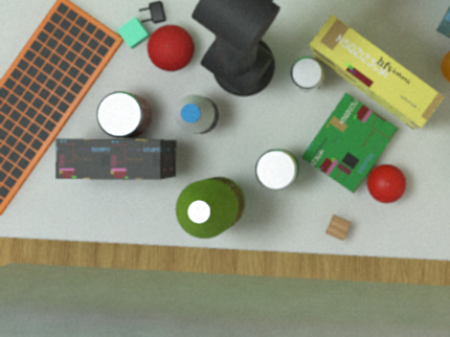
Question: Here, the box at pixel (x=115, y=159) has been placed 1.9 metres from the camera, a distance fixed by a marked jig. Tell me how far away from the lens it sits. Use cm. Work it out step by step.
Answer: Distance from the camera = 190.0 cm (from the question)
Answer: 190.0 cm
